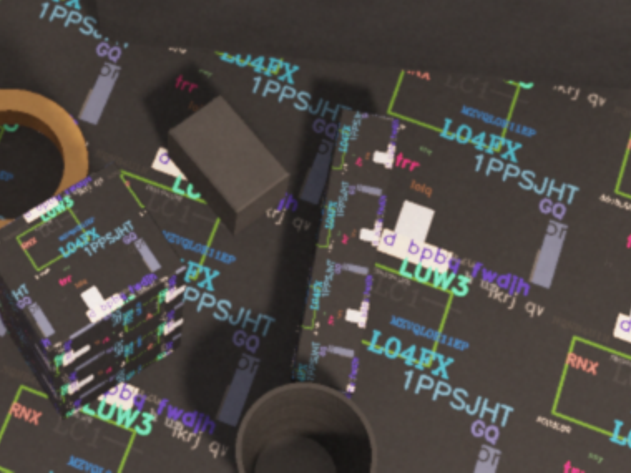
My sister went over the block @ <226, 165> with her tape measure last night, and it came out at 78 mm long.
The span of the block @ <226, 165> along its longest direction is 78 mm.
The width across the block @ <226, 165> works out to 51 mm.
